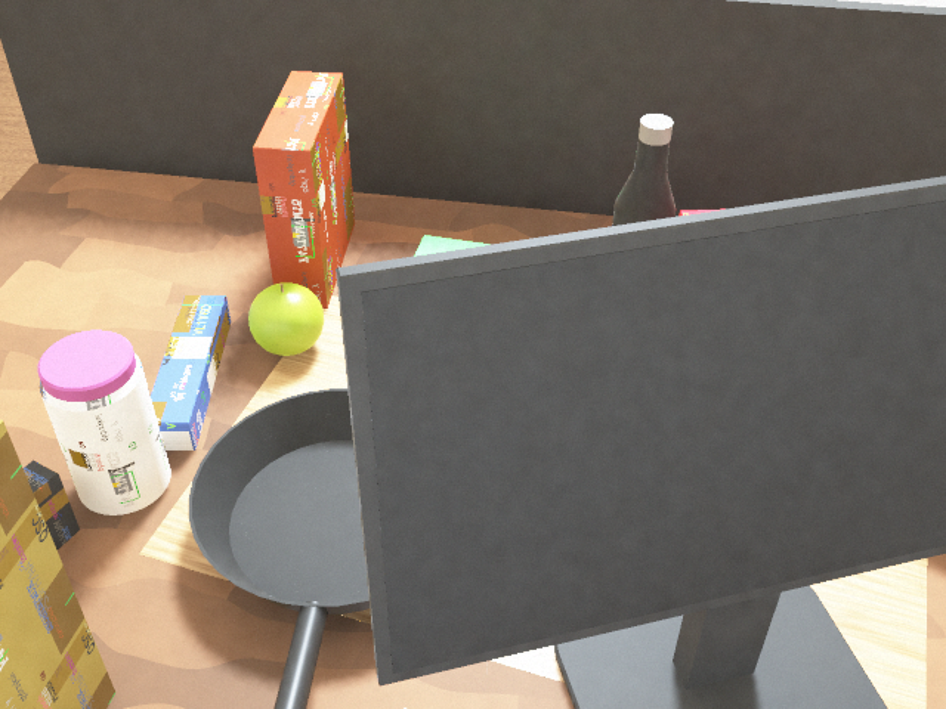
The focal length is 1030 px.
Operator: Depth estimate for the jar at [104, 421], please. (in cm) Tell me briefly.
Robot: Estimated at 81.7cm.
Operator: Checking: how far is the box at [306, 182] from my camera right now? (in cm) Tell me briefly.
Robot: 100.7cm, roughly.
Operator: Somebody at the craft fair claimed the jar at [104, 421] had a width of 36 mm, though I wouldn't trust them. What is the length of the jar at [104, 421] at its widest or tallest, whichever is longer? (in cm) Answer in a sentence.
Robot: I'd say 16cm.
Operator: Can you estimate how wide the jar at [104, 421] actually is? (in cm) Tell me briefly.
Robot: Somewhere near 7.8cm.
